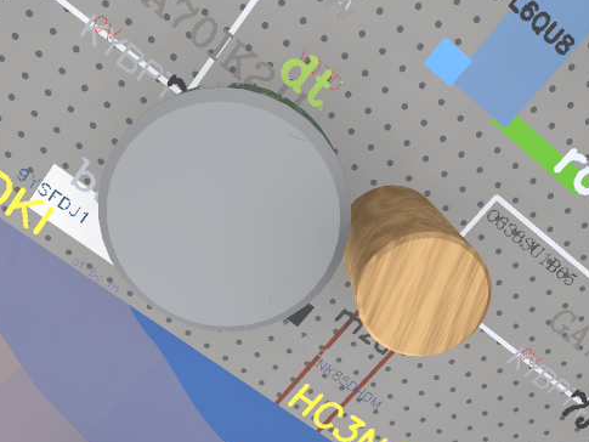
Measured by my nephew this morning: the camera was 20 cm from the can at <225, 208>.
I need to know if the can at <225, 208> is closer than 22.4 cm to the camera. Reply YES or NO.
YES

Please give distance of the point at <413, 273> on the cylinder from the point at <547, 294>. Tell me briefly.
10.1 cm

